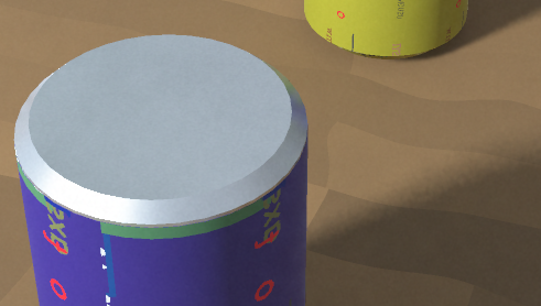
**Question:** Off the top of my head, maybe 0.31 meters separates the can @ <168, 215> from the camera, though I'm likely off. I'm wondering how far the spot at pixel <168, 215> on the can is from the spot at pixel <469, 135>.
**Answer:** As the crow flies, the spot at pixel <168, 215> on the can to the spot at pixel <469, 135> is 0.213 meters.

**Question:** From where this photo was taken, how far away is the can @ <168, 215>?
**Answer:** Seen from the camera, the can @ <168, 215> lies at a depth of 0.329 meters.

